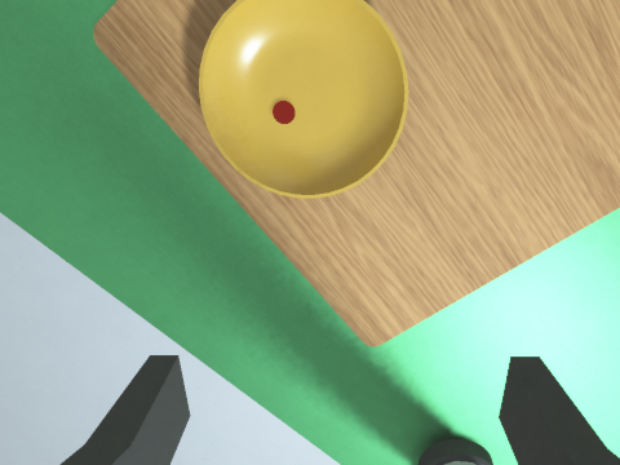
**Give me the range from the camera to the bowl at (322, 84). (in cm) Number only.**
34.7

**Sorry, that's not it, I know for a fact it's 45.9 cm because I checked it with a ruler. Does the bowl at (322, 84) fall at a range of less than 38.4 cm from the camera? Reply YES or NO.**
NO

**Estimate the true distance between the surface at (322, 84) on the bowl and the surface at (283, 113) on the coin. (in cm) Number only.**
5.2

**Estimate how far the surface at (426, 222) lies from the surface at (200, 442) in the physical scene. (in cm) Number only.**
201.7

